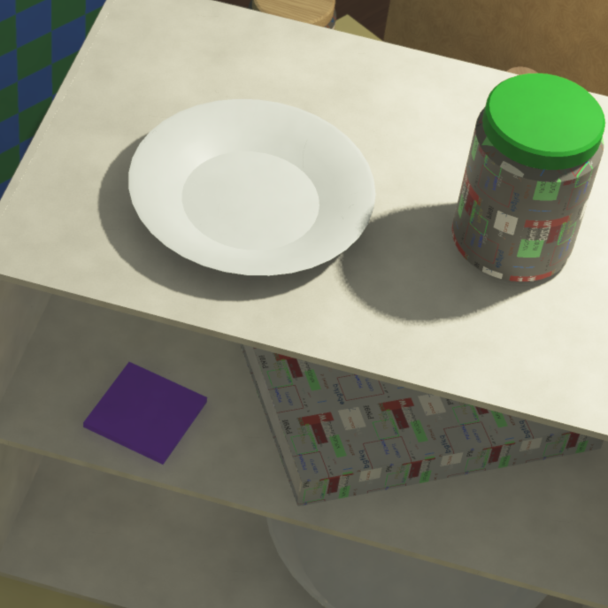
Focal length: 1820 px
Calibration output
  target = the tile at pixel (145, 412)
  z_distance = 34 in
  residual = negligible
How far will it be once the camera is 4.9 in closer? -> Going by the figure you gave, it's 29.1 in.
